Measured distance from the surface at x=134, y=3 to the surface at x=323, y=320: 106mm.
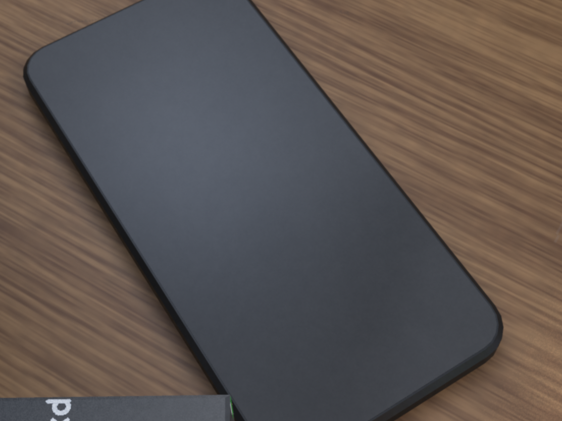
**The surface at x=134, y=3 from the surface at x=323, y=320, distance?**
106mm

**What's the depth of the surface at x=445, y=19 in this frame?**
Approx. 289mm

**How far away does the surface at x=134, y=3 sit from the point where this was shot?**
Approx. 285mm

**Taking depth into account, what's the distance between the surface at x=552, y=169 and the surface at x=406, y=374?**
Approx. 70mm

